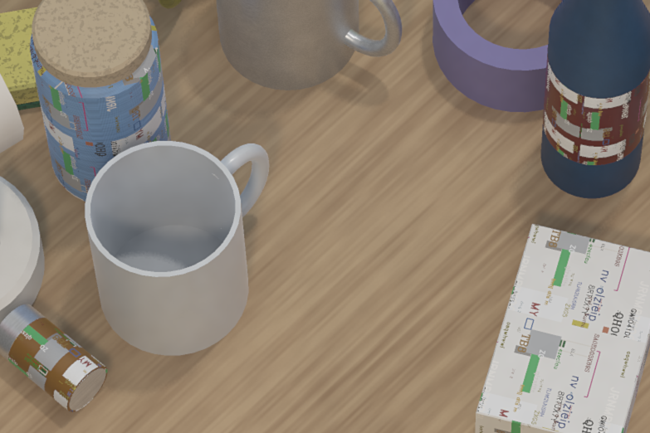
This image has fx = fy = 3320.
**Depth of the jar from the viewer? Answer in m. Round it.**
1.9

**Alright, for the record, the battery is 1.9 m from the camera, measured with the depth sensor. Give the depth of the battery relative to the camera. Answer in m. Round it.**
1.9

